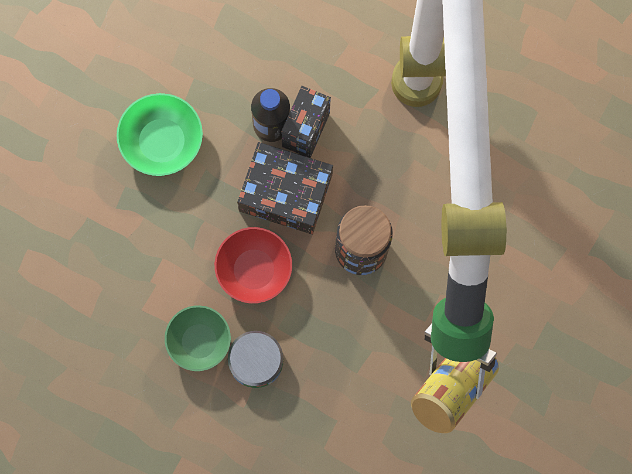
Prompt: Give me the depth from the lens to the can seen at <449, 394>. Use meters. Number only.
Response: 1.7

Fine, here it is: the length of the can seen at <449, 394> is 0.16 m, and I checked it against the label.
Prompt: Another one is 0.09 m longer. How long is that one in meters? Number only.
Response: 0.25

